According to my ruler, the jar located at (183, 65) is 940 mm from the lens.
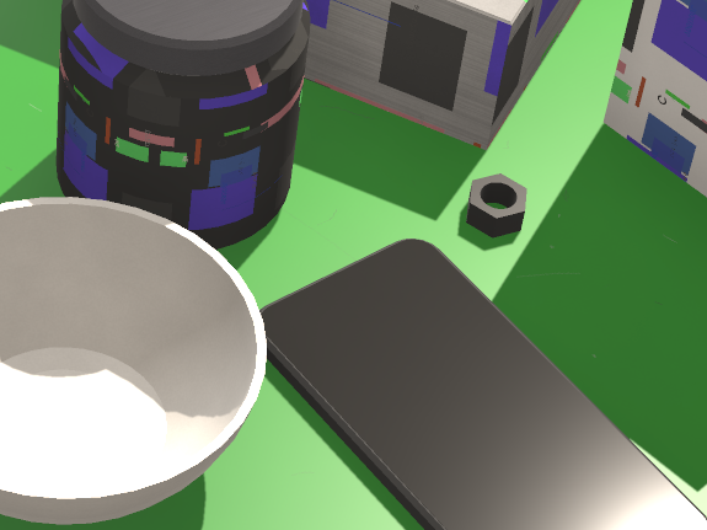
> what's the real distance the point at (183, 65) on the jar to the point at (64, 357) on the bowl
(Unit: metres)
0.116
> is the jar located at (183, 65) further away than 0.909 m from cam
yes
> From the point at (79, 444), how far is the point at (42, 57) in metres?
0.204
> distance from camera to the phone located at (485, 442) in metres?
0.955
